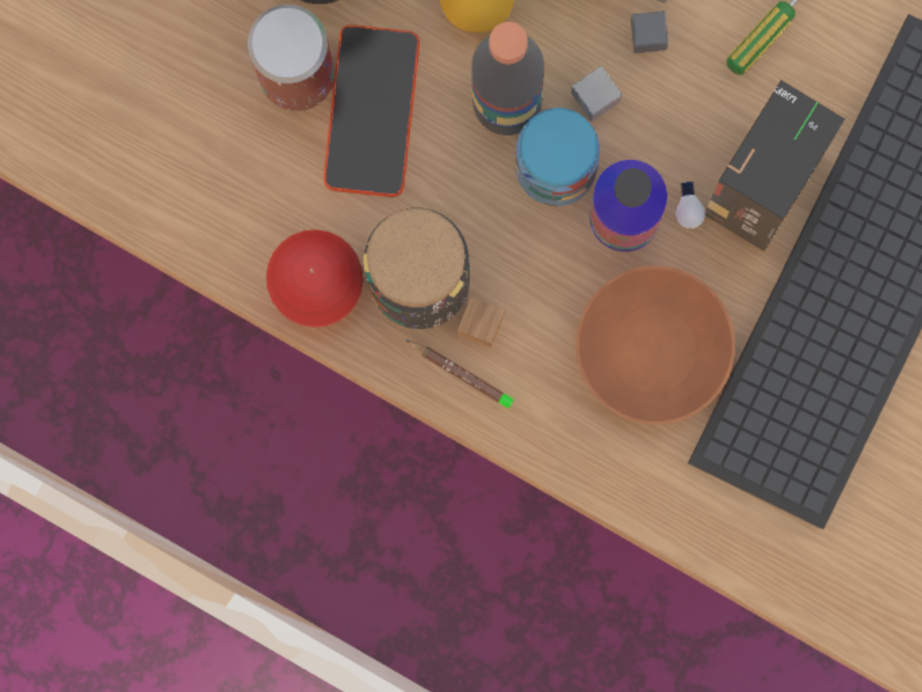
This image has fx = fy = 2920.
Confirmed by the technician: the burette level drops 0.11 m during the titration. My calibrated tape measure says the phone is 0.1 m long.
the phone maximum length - 0.1 m
